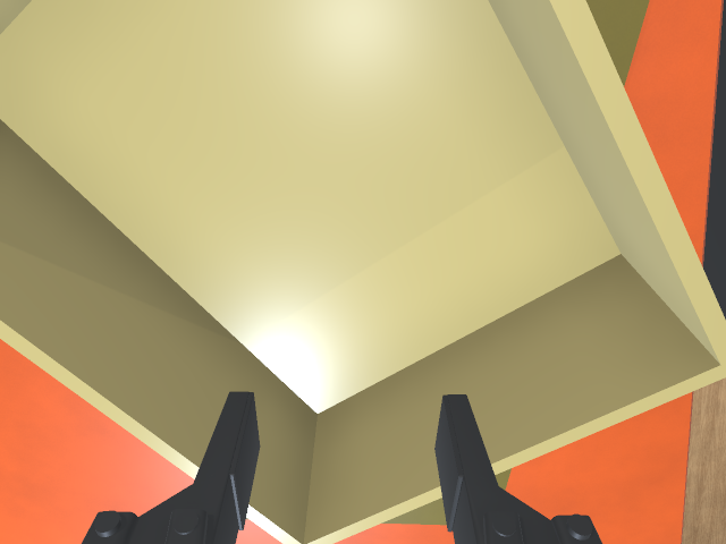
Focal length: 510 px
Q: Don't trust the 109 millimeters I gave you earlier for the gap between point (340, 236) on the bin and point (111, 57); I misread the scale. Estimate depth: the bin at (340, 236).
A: Approximately 253 millimeters
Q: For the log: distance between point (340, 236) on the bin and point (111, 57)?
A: Approximately 125 millimeters
